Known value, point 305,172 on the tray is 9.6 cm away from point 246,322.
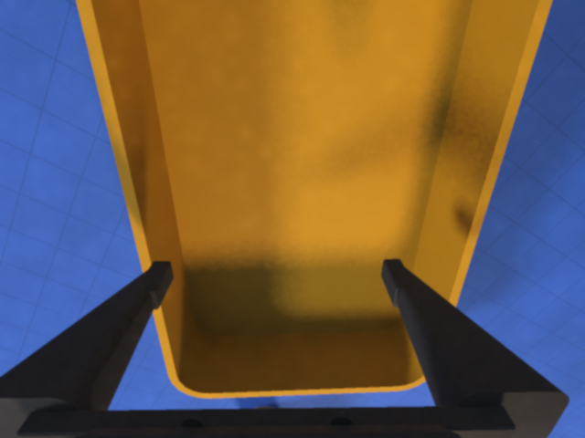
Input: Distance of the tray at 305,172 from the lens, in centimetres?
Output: 14.8 cm
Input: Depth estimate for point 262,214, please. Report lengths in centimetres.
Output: 15.7 cm
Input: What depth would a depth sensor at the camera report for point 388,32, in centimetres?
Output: 12.4 cm
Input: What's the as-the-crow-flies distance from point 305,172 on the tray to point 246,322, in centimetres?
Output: 9.6 cm
